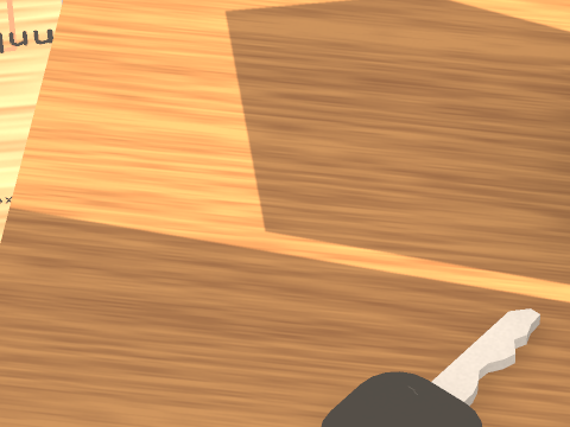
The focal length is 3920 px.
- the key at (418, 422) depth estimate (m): 0.68
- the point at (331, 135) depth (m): 0.73
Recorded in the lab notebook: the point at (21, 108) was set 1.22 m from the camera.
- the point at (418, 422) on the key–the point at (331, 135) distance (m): 0.08
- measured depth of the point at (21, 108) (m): 1.22
